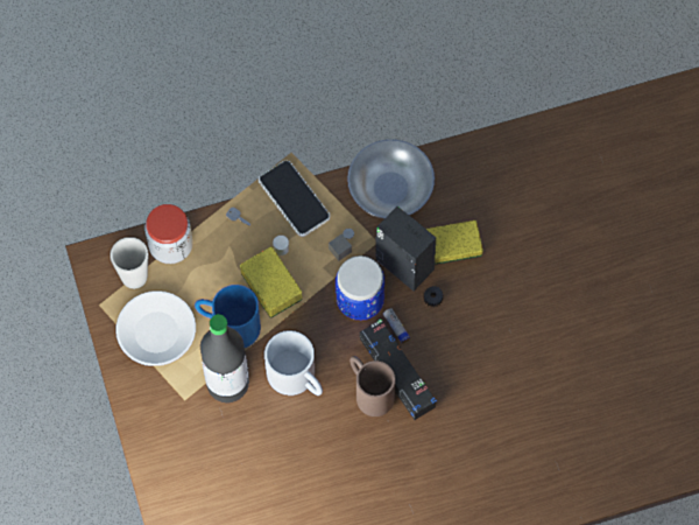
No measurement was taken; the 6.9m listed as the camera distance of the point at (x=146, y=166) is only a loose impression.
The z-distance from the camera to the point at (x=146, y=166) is 5.5m.
